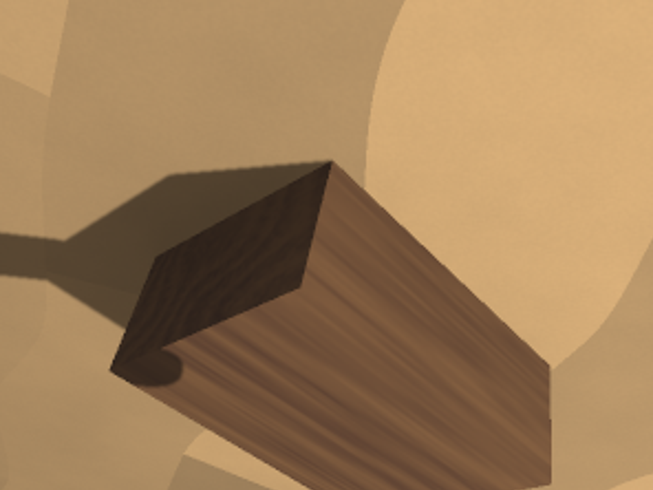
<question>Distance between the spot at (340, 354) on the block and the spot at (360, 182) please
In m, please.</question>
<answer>0.03m</answer>
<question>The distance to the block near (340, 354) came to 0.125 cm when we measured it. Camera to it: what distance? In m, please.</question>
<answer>It looks closer to 0.125m, so I'd double-check that 0.125 cm.</answer>
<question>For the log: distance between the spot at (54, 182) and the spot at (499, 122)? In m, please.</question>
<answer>0.082m</answer>
